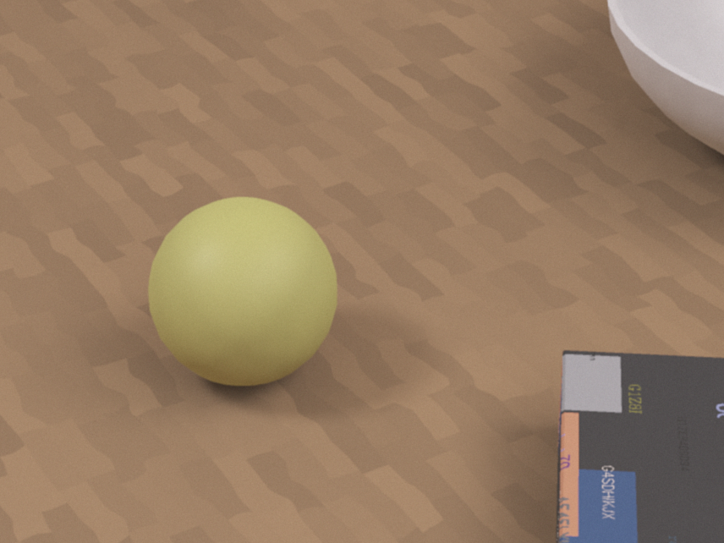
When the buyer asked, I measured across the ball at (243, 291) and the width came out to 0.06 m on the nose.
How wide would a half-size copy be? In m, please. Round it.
0.03 m
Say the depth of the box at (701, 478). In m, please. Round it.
around 0.59 m
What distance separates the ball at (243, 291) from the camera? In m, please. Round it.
around 0.63 m
